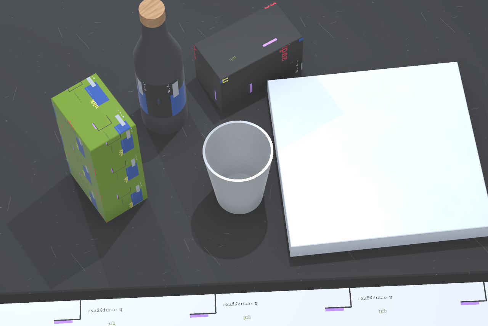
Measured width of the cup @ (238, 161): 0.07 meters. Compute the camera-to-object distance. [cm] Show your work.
True size ≈ 7.0 cm (your figure)
Endpoints: (209, 176), (272, 155)
Apparent size = sqrt((272 - 209)^2 + (176 - 155)^2) = 66 px
Focal length ≈ 1320 px
Distance = focal length * true size / apparent size = 1320 * 7.0 / 66 = 140.0 cm
